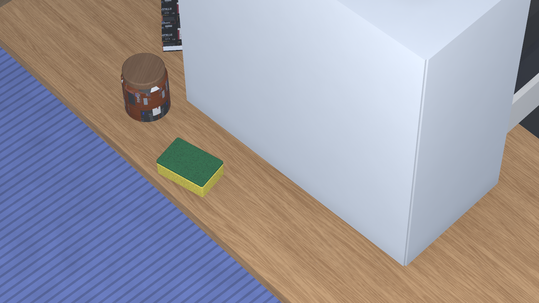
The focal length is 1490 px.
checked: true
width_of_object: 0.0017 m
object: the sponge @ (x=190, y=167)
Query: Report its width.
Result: I think there's been a mix-up: it looks like 0.07 m, not 0.0017 m.
